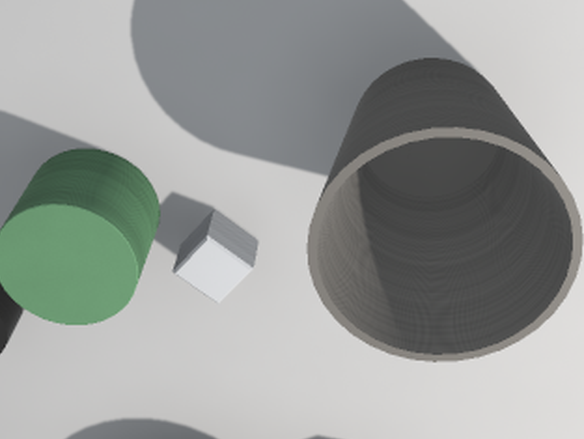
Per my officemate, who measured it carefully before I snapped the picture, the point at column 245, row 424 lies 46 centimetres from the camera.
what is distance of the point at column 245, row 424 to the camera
Depth: 46 centimetres.
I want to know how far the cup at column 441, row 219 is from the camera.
Depth: 37.7 centimetres.
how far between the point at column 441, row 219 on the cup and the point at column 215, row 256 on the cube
Straight line: 8.8 centimetres.
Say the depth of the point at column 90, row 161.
38.4 centimetres.
